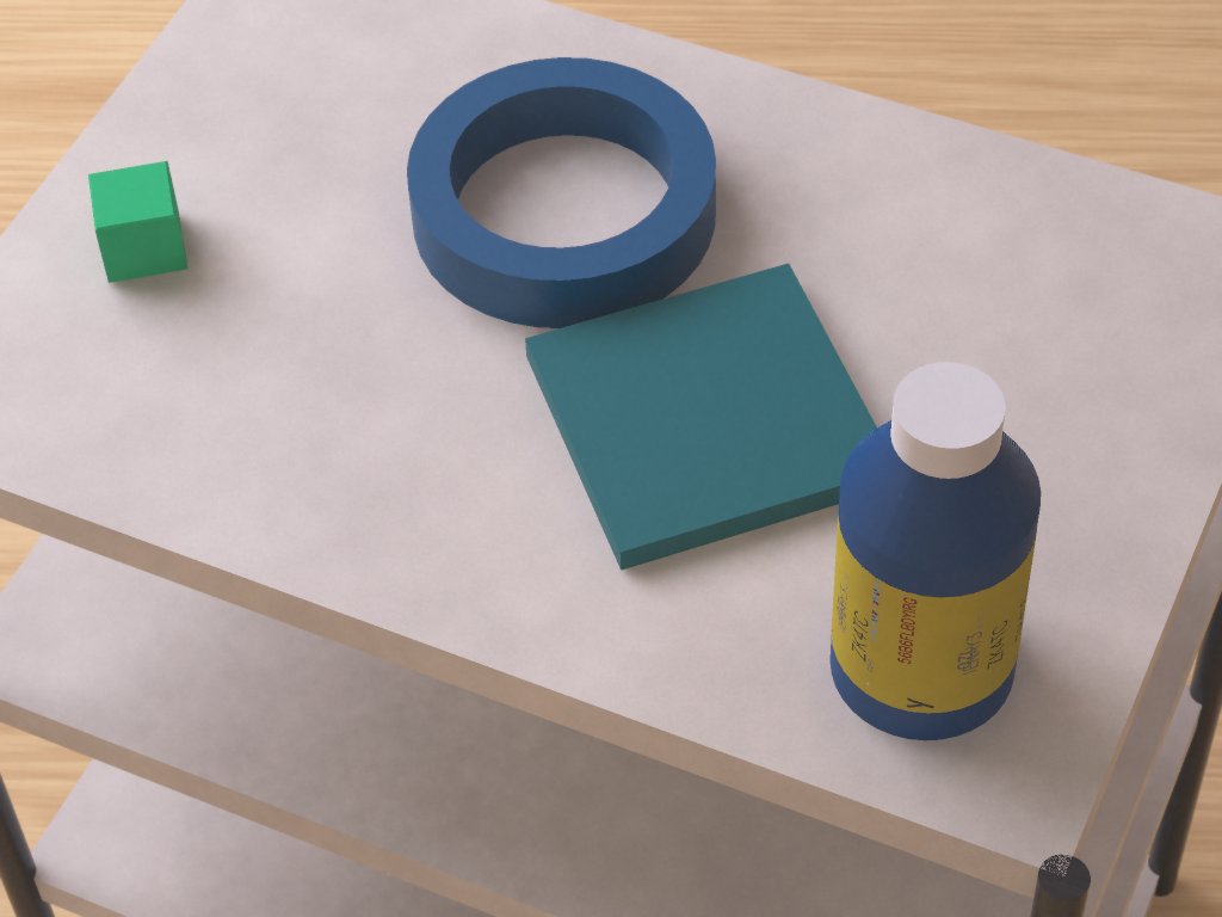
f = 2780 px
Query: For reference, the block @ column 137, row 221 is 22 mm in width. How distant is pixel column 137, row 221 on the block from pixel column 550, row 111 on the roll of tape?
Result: Straight line: 120 mm.
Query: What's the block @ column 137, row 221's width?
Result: I'll go with the given 22 mm.
